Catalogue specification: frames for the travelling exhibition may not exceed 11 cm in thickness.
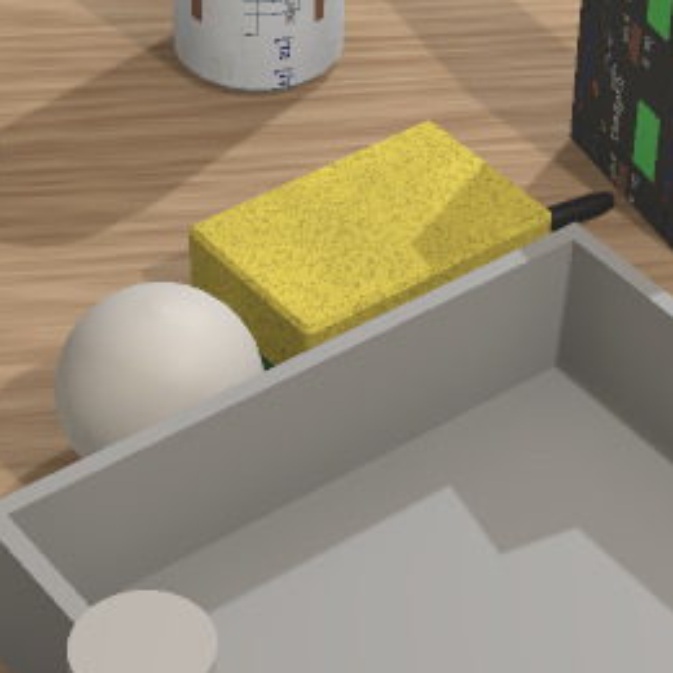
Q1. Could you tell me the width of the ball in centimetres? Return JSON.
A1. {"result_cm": 6.4}

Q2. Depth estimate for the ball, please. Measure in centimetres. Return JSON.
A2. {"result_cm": 84}

